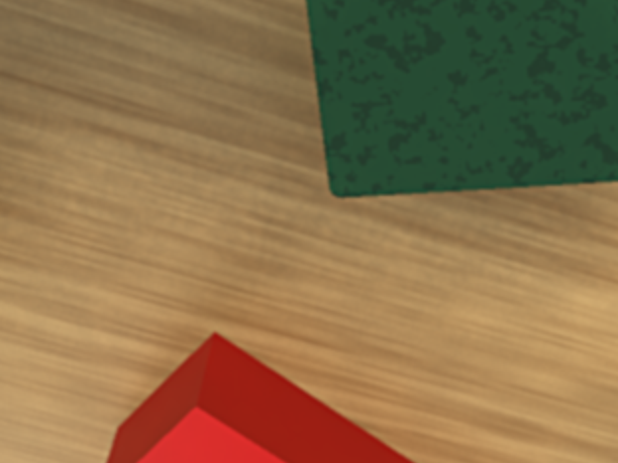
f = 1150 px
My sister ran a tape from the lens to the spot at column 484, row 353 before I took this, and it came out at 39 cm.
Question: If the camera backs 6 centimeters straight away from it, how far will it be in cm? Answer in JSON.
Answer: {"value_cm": 45}

